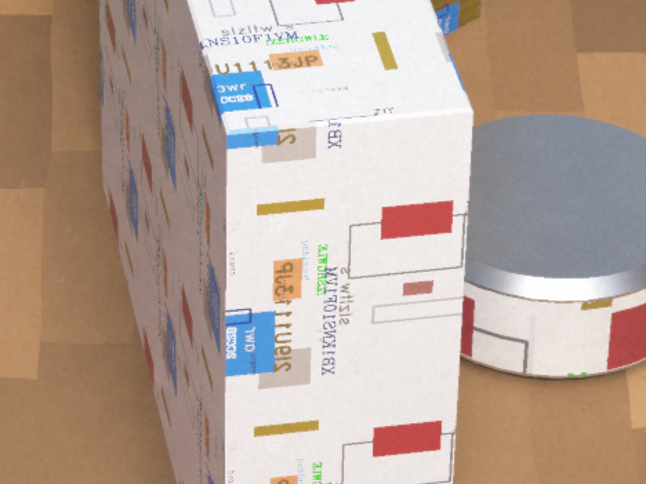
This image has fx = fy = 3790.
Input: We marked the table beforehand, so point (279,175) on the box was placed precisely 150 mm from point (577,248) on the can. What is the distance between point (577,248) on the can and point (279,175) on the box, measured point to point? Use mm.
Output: 150 mm
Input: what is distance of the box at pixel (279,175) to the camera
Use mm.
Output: Approximately 660 mm
